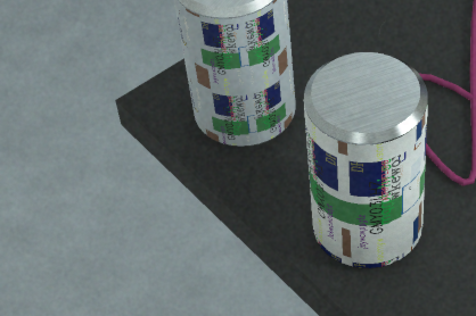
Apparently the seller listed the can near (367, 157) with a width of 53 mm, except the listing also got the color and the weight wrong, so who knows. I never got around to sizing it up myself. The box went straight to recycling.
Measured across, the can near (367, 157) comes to 63 mm.
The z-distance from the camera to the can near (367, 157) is 650 mm.
